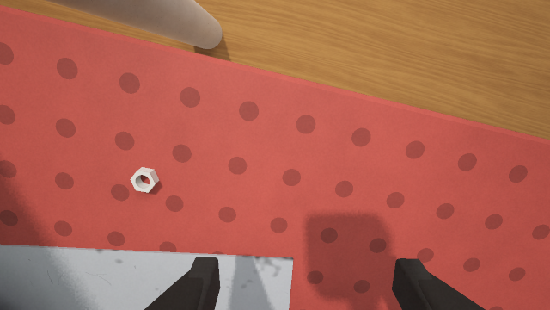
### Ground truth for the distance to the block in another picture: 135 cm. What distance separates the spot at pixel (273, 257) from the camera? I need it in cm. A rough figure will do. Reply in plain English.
14 cm or so.

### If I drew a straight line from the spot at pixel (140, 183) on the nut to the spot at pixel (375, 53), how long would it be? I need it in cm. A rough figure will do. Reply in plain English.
~85 cm

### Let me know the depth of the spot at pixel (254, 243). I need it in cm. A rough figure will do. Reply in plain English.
The camera is 14 cm from the spot at pixel (254, 243).

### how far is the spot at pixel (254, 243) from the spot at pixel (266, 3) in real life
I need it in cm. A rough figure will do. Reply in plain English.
It comes to 81 cm.

